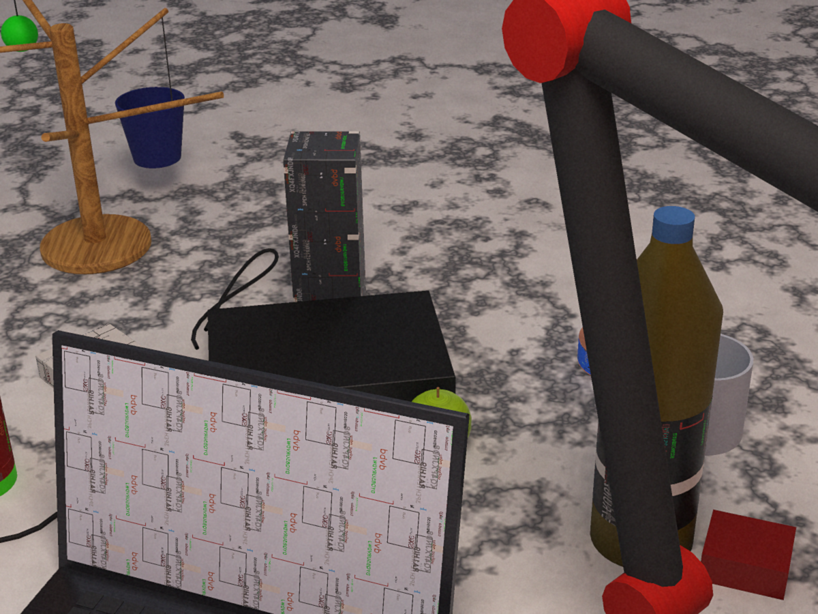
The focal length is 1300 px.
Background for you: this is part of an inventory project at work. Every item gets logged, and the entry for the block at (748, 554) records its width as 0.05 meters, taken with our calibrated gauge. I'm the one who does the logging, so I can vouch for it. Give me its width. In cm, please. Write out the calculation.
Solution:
Real size = 5.0 cm (from the question)
Answer: 5.0 cm
